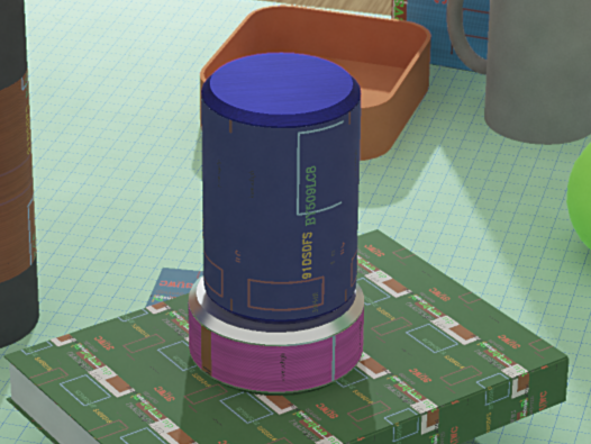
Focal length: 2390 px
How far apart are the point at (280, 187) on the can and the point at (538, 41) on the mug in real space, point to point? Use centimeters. 41.4 cm
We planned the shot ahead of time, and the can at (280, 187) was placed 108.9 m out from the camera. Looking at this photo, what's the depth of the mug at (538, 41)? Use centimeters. 146.1 cm
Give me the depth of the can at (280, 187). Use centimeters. It looks closer to 108.9 cm, so I'd double-check that 108.9 m.
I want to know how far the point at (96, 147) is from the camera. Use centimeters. 148.4 cm
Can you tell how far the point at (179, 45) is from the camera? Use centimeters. 162 cm
